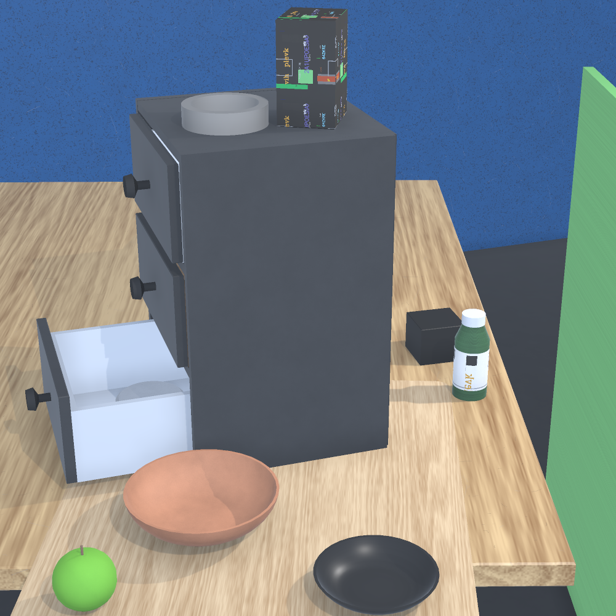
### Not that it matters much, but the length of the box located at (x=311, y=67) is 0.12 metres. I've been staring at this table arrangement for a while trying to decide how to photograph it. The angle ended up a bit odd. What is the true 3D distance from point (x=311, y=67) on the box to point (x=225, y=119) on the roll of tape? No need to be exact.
About 0.1 metres.

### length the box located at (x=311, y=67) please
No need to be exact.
0.12 metres.

